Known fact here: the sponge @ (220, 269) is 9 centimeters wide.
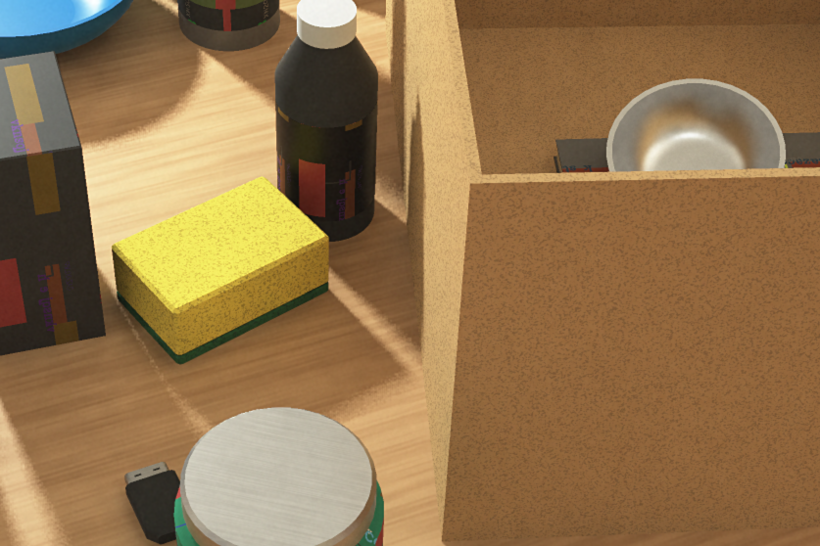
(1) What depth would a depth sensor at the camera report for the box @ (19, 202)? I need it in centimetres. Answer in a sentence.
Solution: It's 106 centimeters away.
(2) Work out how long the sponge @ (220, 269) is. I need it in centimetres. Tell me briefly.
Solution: 13 centimeters.
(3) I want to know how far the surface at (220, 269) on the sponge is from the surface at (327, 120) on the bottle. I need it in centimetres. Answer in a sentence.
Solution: I get 12 centimeters.
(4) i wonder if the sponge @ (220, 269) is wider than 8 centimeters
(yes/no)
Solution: Yes.
